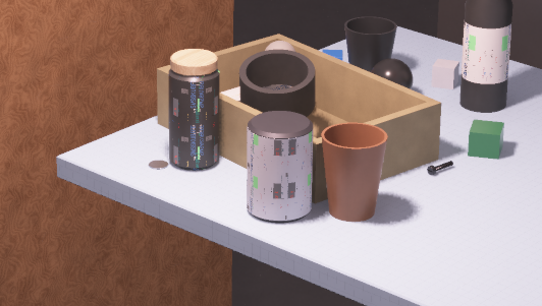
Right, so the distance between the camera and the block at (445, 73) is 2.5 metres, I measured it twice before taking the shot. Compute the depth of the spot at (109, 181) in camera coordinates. 2.2 metres
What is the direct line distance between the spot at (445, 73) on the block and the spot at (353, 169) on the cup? 0.4 metres
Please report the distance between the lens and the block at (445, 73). 2.5 metres
